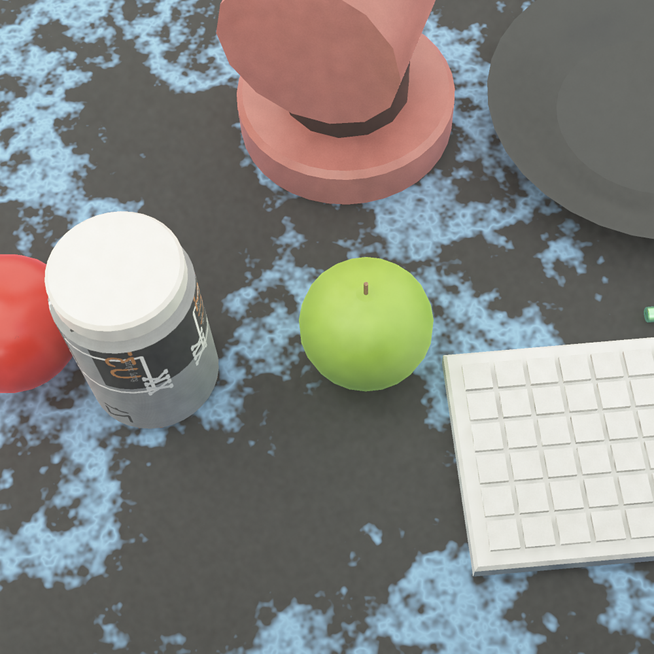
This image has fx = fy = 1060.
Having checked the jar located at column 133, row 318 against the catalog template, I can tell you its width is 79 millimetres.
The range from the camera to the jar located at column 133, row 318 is 548 millimetres.
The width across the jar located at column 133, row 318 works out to 79 millimetres.
